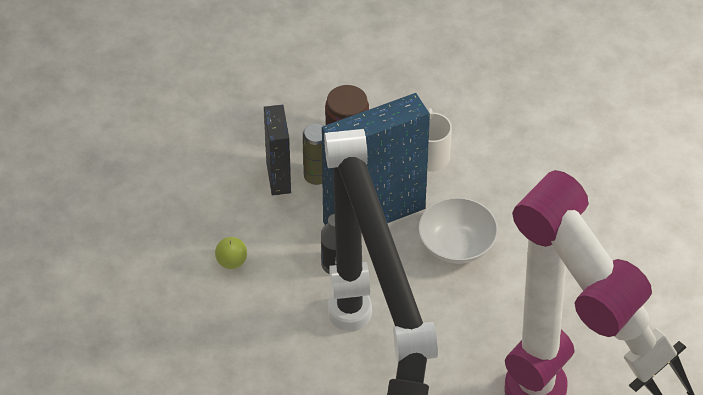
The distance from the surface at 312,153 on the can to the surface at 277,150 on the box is 8 centimeters.
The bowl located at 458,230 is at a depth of 419 centimeters.
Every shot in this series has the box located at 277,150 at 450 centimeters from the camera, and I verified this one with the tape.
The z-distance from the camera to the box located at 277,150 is 450 centimeters.
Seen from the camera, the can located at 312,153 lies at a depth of 455 centimeters.
